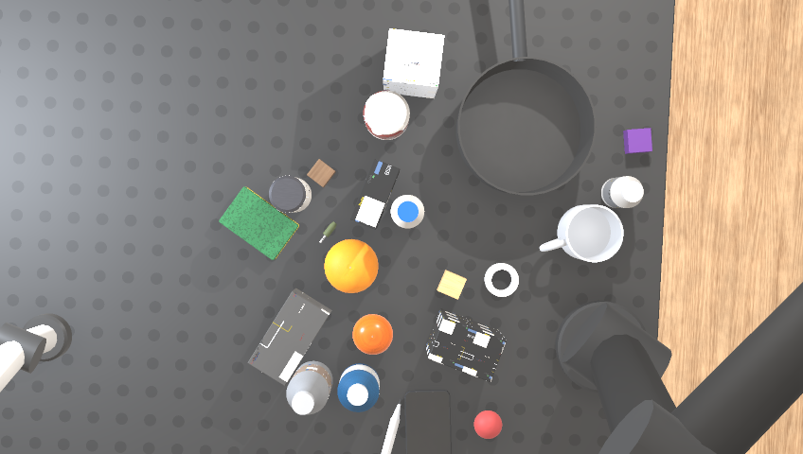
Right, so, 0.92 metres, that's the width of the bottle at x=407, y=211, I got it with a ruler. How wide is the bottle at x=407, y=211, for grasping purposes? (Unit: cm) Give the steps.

0.92 metres can't be right, so I'll go by the picture.
Distance ~ 181.2 cm
Edges: (391, 211), (423, 211)
Size in the image = 423 - 391 = 32 px
Focal length ~ 1260 px
Actual size = distance * size in the image / focal length = 181.2 * 32 / 1260 = 4.6 cm
